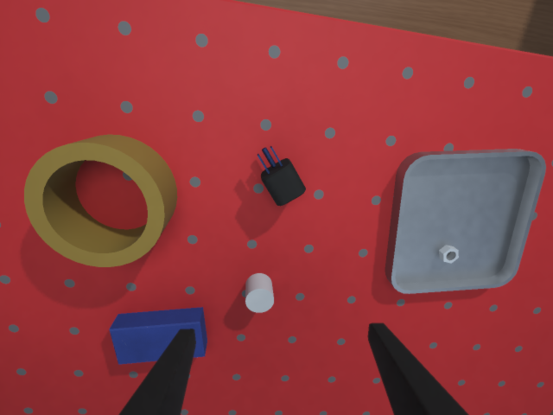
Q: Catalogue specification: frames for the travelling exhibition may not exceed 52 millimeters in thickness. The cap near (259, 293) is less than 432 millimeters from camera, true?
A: yes
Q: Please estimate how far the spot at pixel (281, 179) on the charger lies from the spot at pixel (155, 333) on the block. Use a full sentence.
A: The straight-line distance between the spot at pixel (281, 179) on the charger and the spot at pixel (155, 333) on the block is 200 millimeters.
